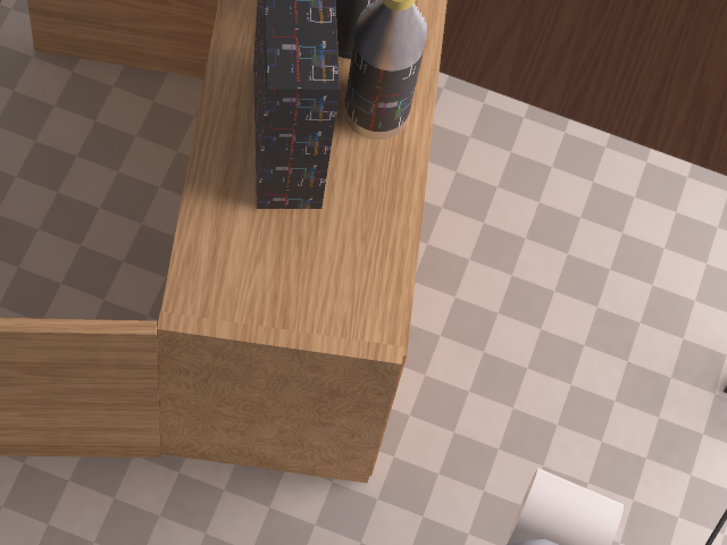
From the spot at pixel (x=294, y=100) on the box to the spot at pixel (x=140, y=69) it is 2 feet.
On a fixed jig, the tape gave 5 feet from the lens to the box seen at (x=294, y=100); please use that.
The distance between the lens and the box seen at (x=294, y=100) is 5 feet.
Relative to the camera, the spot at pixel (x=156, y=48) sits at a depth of 7 feet.
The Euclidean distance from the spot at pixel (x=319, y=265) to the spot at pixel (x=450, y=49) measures 6 feet.
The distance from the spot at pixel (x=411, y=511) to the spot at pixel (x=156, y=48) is 2 feet.
